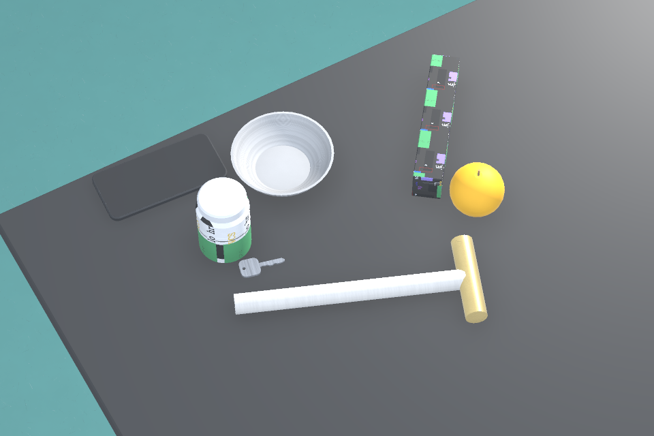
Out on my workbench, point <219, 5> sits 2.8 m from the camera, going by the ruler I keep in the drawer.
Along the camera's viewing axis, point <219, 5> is 2.8 m out.
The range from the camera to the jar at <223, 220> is 1.8 m.
